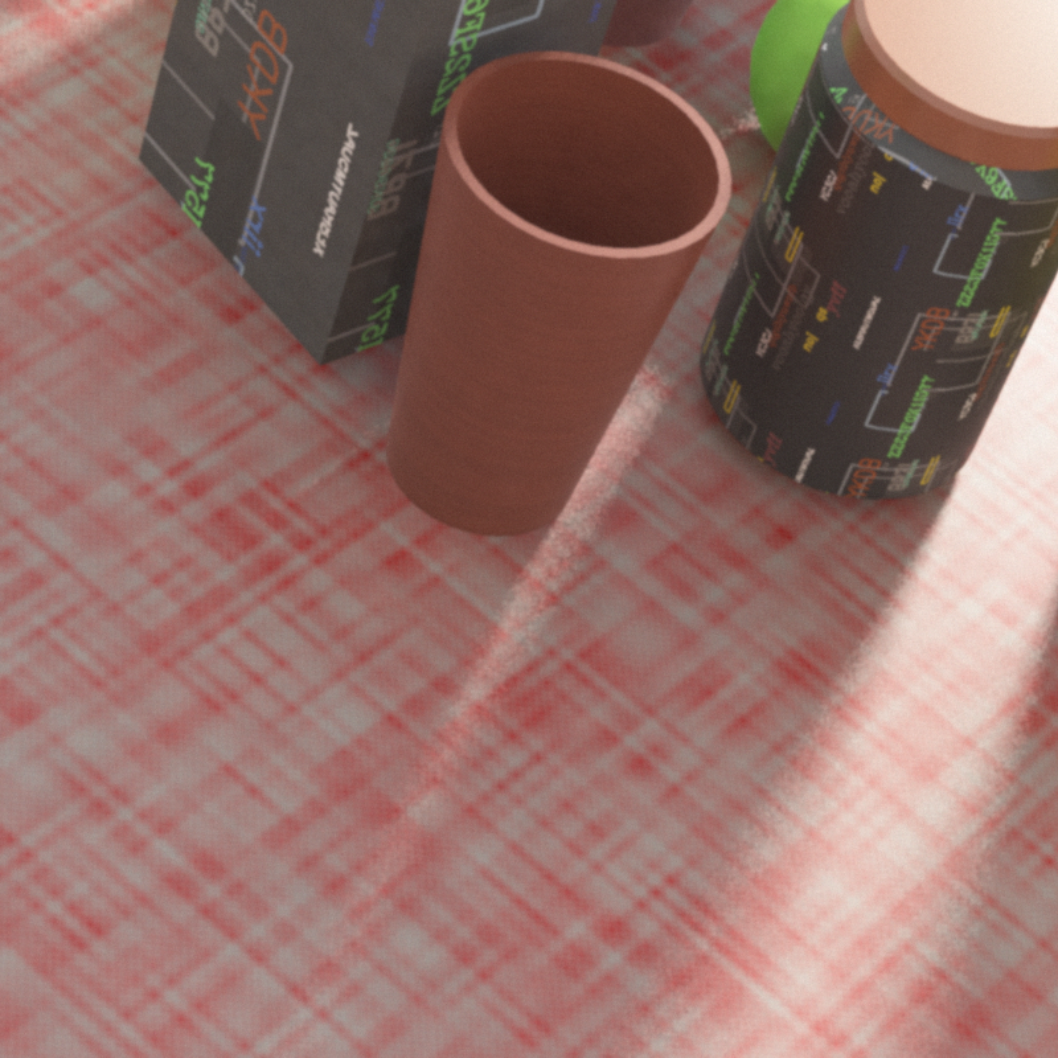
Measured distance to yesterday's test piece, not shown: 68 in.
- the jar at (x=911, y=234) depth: 39 in
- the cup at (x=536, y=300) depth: 37 in
